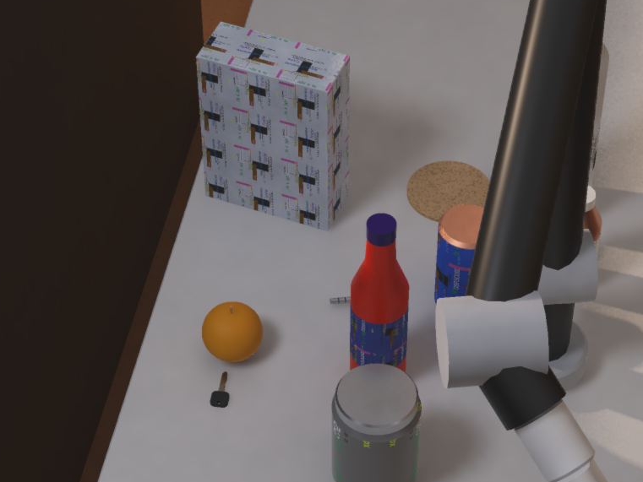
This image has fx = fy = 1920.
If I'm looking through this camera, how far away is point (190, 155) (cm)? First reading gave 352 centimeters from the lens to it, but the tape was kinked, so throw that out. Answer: 345
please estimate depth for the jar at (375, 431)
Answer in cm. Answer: 185
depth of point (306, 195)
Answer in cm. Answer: 217
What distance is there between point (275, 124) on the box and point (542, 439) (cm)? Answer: 67
